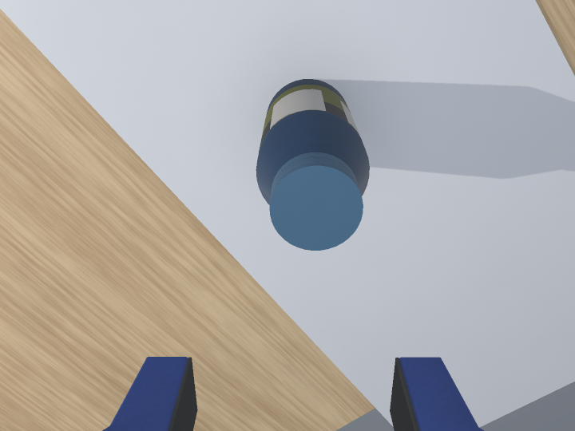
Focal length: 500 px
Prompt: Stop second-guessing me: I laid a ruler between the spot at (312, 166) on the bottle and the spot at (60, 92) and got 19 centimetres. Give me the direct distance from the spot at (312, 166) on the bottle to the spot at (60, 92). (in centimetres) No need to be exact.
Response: 19 centimetres

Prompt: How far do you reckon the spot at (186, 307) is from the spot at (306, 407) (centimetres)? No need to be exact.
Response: 13 centimetres

